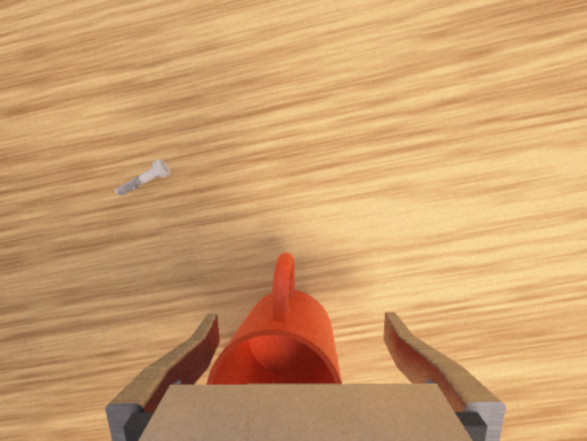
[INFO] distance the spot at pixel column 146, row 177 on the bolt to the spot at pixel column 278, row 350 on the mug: 18.4 cm
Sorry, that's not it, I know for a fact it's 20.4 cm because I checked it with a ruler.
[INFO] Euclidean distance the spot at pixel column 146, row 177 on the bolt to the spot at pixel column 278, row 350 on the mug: 20.4 cm
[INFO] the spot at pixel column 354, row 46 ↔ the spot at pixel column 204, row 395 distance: 28.5 cm
